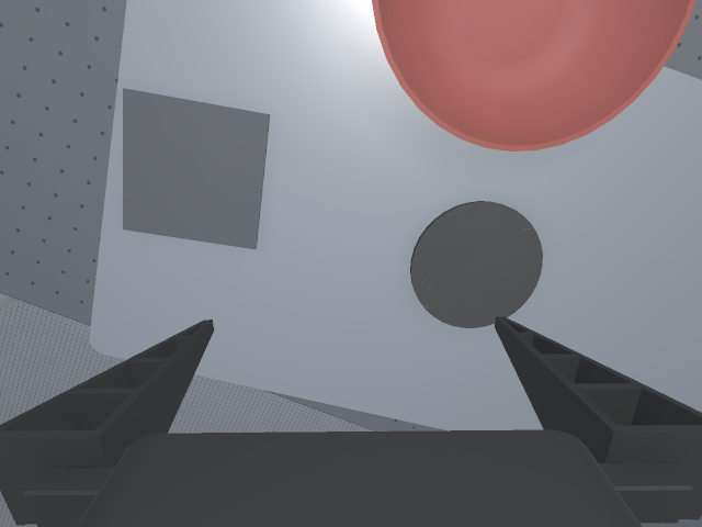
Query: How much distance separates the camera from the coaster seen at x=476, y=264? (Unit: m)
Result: The camera is separated from the coaster seen at x=476, y=264 by 0.27 metres.
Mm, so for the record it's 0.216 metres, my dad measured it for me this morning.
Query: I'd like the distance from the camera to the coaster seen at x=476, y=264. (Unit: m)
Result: Seen from the camera, the coaster seen at x=476, y=264 lies at a depth of 0.216 metres.
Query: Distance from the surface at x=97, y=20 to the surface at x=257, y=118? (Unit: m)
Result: The direct distance between the surface at x=257, y=118 and the surface at x=97, y=20 works out to 0.08 metres.
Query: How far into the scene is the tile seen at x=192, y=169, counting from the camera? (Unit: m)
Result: The tile seen at x=192, y=169 has a depth from the camera of 0.197 metres.
